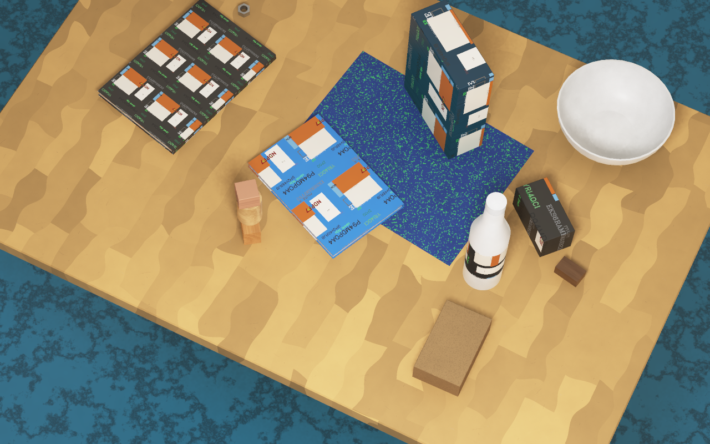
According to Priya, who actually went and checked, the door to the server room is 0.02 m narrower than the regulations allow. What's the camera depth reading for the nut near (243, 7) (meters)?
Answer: 3.02 m
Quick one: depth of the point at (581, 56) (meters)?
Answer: 3.99 m
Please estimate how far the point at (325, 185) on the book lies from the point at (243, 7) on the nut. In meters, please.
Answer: 0.37 m
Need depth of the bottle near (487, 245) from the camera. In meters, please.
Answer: 2.67 m
